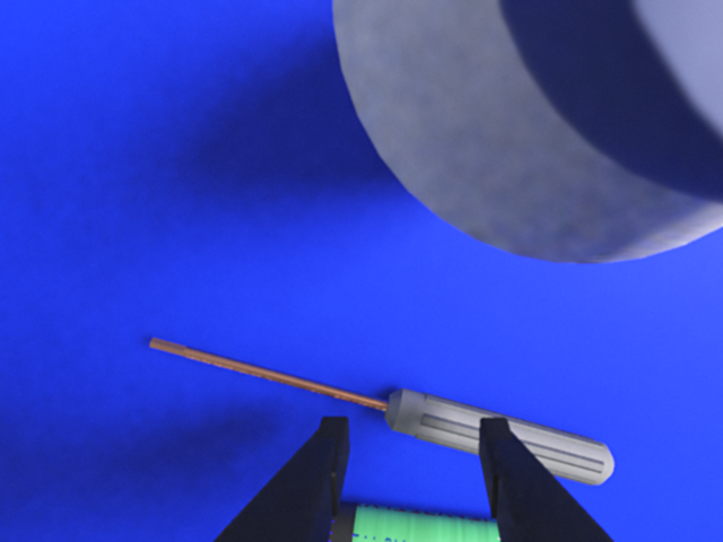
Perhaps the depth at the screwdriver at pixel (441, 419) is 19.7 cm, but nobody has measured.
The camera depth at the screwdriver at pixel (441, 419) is 14.3 cm.
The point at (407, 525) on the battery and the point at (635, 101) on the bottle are 16.3 cm apart.
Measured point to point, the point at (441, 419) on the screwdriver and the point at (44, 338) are 12.3 cm apart.
